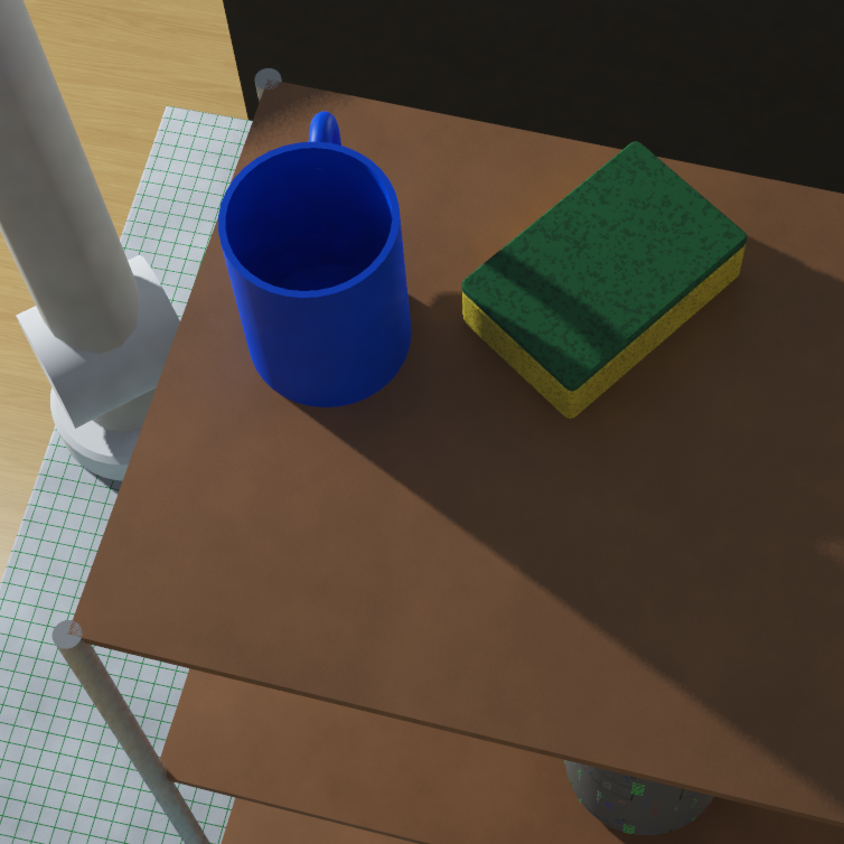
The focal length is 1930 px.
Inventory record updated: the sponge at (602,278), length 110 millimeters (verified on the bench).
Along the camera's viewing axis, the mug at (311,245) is 835 millimeters out.
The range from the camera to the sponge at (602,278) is 811 millimeters.
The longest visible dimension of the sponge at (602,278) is 110 millimeters.
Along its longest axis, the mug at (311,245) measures 115 millimeters.
